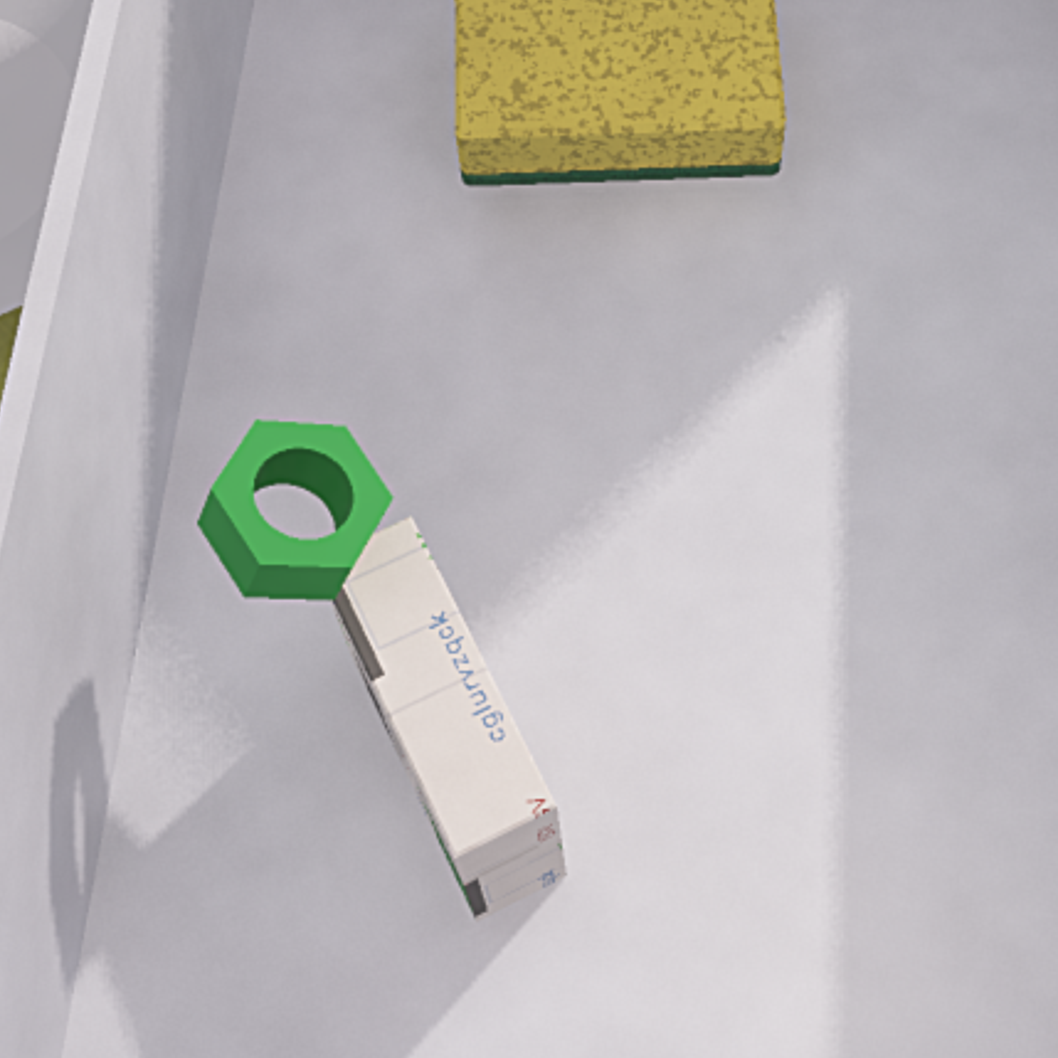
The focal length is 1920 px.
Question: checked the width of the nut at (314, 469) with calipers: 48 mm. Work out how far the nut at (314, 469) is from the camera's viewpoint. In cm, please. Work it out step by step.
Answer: Physical size ~ 4.8 cm (given)
Edges: (221, 469), (360, 549)
Size in pixels = sqrt((360 - 221)**2 + (549 - 469)**2) = 160 px
Distance = focal length * physical size / size in pixels = 1920 * 4.8 / 160 = 57.6 cm
